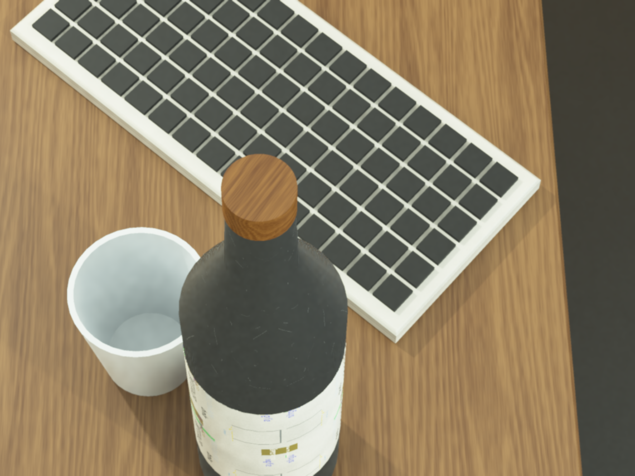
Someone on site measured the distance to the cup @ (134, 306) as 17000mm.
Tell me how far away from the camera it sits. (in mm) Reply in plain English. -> I think there's been a mix-up: it looks like 993mm, not 17000mm.
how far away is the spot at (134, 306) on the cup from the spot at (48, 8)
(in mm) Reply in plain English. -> Somewhere around 204mm.
